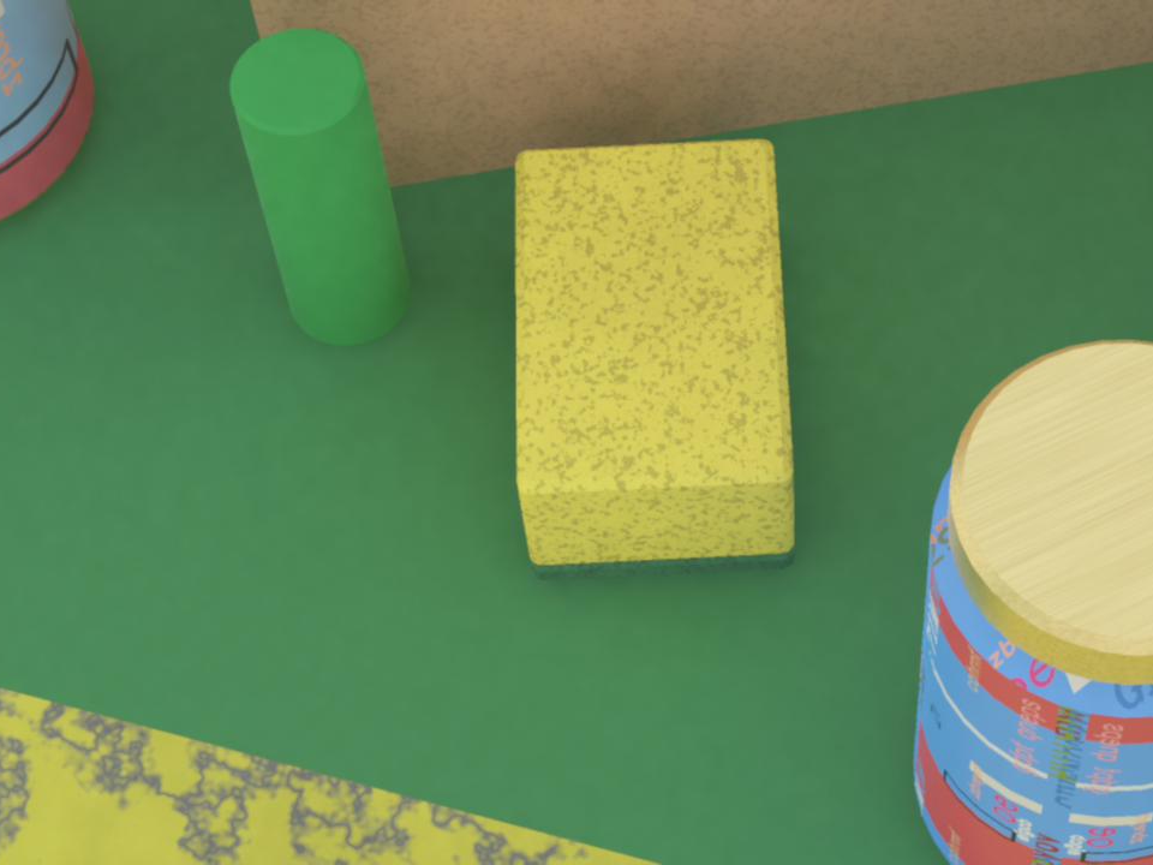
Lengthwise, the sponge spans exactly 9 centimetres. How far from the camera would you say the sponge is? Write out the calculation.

True size ≈ 9.0 cm (from the question)
Opposite edges: (639, 146), (659, 574)
Size in pixels = √((659 − 639)² + (574 − 146)²) = 428 px
Focal length ≈ 2880 px
Depth = focal length × true size ÷ size in pixels = 2880 × 9.0 ÷ 428 = 60.6 cm
